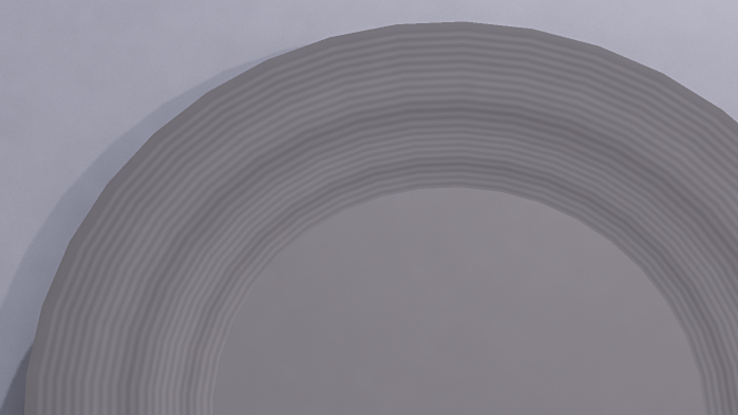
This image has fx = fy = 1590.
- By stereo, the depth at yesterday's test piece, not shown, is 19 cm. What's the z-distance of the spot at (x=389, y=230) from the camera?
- 52 cm
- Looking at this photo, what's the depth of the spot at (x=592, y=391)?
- 49 cm
